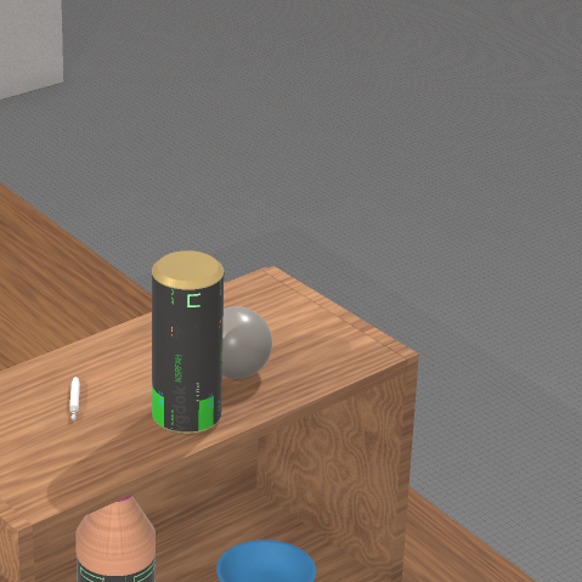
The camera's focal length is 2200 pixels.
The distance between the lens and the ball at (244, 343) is 1.7 m.
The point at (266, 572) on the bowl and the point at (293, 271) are 2.15 m apart.
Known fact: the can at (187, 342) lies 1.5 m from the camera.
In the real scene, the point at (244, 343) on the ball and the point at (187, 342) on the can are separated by 0.08 m, point to point.
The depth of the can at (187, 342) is 1.5 m.
